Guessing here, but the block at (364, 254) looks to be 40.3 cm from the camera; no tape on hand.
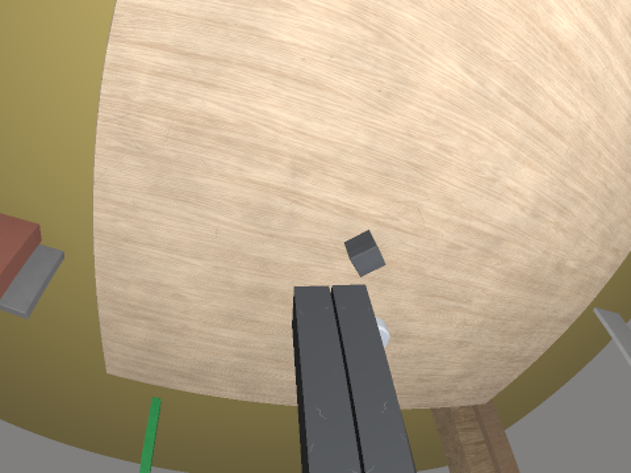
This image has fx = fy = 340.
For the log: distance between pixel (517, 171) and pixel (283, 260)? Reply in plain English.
30.6 cm
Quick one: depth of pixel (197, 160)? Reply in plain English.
I'd say 30.1 cm.
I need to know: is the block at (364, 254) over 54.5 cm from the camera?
No.
